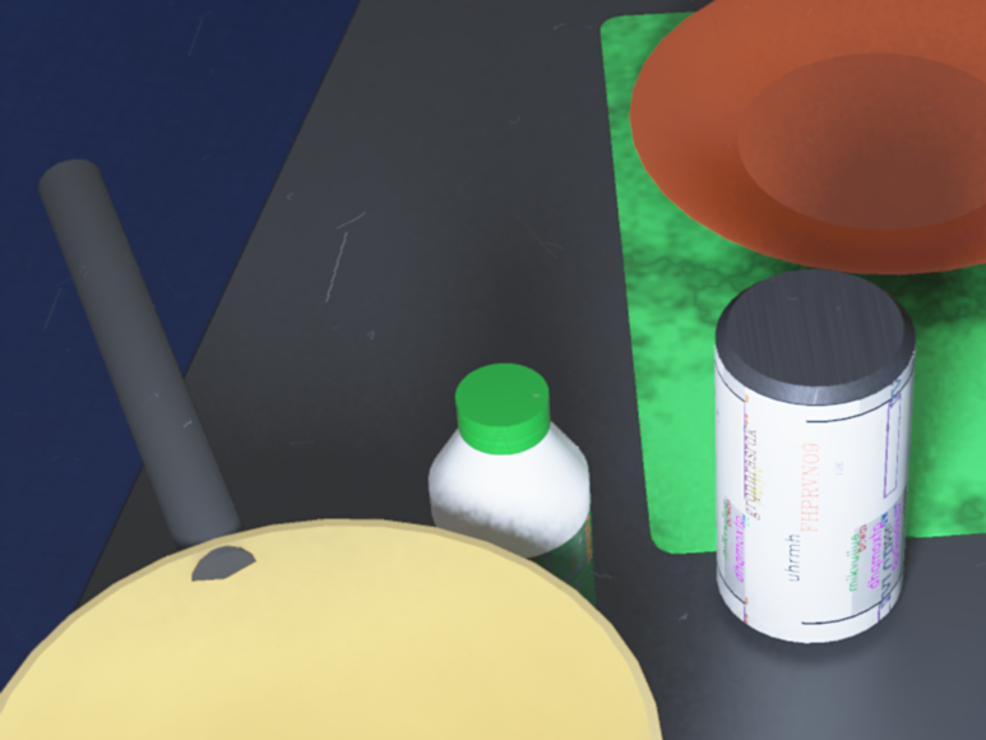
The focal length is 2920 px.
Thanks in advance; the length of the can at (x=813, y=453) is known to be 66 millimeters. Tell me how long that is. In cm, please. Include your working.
Actual size ≈ 6.6 cm (from the question)
There's nothing to calculate: the length is 6.6 cm.
